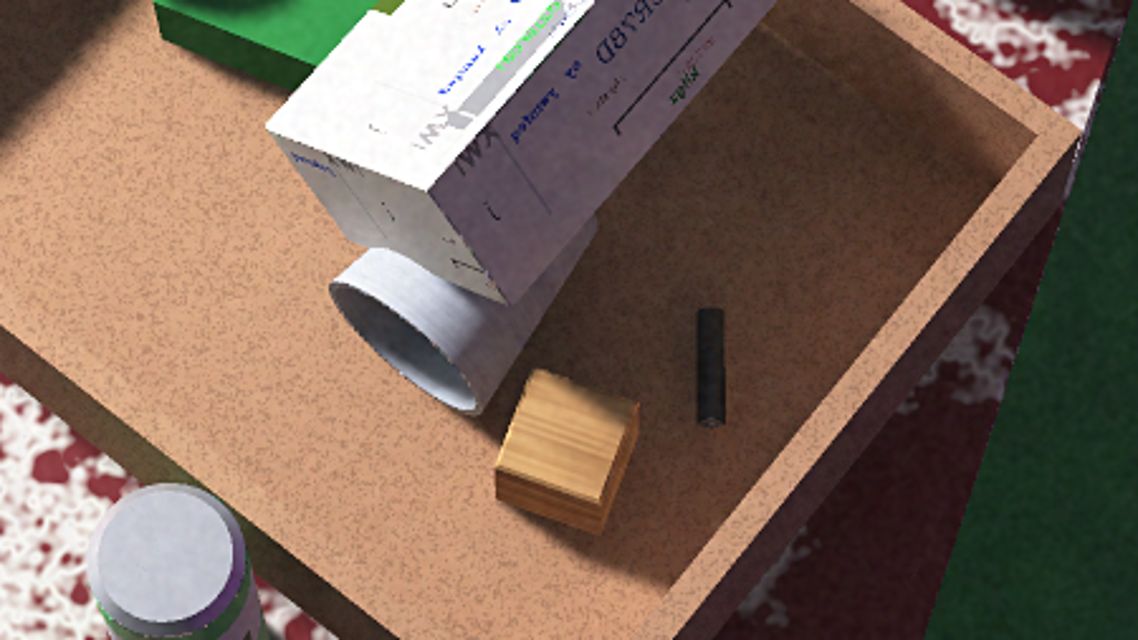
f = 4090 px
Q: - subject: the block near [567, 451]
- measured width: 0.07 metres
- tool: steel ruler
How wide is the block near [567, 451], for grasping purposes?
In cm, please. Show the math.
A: Real size ≈ 7.0 cm (your figure)
No estimate is needed, so the answer is 7.0 cm.
